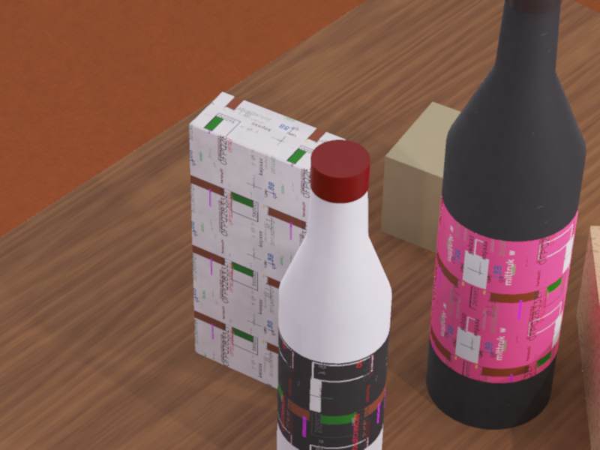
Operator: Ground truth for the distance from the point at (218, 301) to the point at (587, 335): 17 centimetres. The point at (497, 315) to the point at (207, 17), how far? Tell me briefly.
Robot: 147 centimetres
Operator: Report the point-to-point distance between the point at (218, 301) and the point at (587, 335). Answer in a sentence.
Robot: It's 17 centimetres, as stated.
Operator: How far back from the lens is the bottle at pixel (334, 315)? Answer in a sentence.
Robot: The camera is 78 centimetres from the bottle at pixel (334, 315).
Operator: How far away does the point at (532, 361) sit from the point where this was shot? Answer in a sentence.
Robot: That's 86 centimetres.
